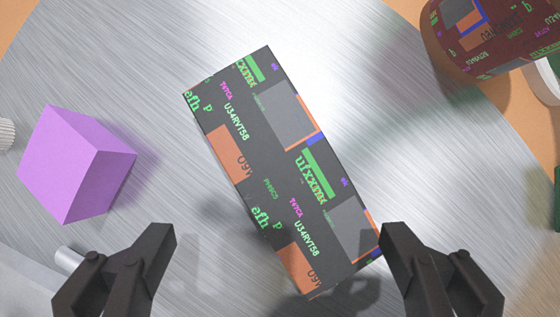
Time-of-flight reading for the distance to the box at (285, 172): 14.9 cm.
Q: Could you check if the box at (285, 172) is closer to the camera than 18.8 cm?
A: Yep
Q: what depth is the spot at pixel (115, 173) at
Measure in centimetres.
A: The camera is 16.5 cm from the spot at pixel (115, 173).
